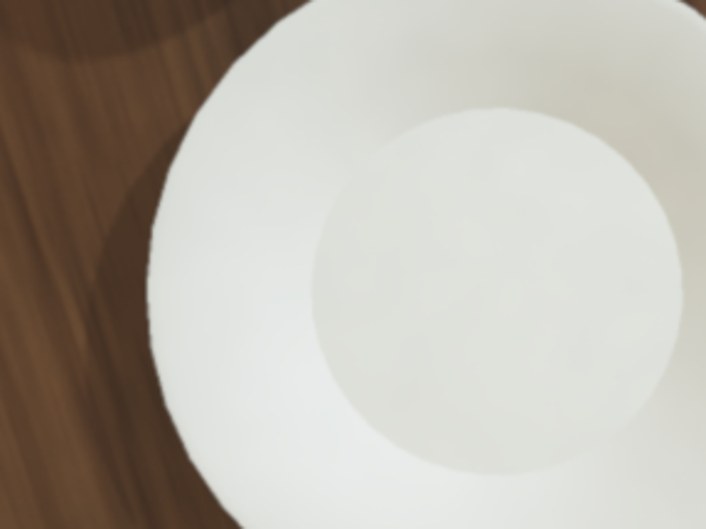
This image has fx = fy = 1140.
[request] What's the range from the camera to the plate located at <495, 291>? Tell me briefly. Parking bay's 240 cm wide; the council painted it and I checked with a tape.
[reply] 28.1 cm or so.
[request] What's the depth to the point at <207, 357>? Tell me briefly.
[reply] Somewhere near 28.1 cm.
